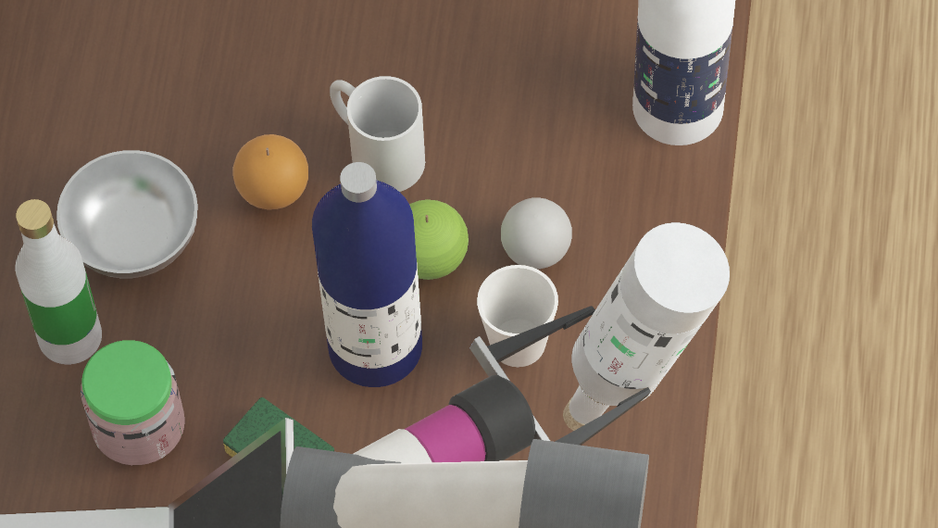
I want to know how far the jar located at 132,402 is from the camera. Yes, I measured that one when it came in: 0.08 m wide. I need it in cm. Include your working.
Physical span: about 8.0 cm (your figure)
Opposite edges: (86, 415), (177, 389)
Apparent span = sqrt((177 - 86)^2 + (415 - 389)^2) = 95 px
Focal length: about 3030 px
Depth = focal length * physical span / apparent span = 3030 * 8.0 / 95 = 255.2 cm
